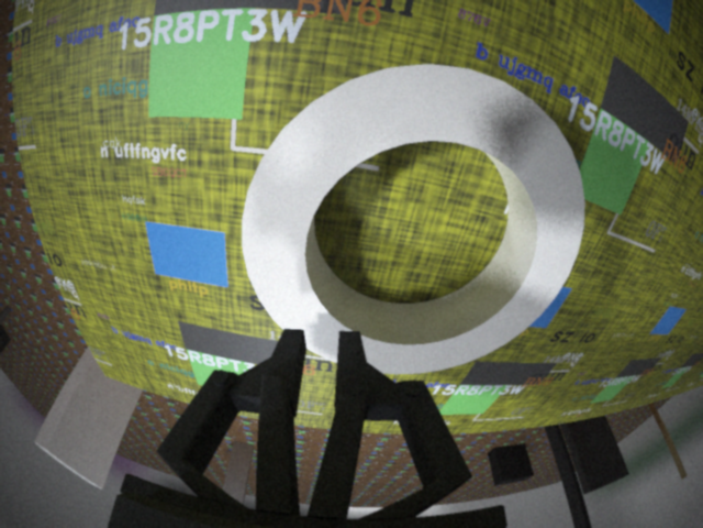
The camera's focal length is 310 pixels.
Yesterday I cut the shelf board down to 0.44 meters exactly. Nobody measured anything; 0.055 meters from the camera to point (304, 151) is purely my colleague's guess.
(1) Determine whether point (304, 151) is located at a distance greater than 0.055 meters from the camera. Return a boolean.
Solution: true
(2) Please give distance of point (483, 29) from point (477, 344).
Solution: 0.116 meters
